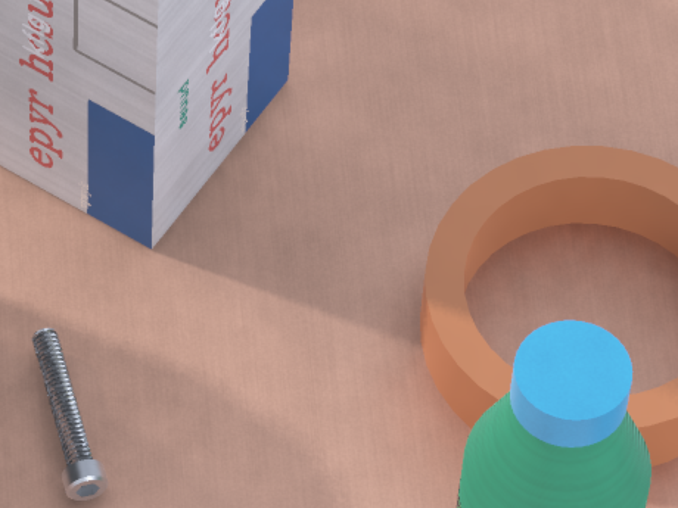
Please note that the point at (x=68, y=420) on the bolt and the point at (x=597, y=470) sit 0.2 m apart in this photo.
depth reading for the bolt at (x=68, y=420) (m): 1.4
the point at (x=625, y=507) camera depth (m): 1.2
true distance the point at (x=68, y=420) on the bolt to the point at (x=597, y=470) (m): 0.2
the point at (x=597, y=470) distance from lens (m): 1.2
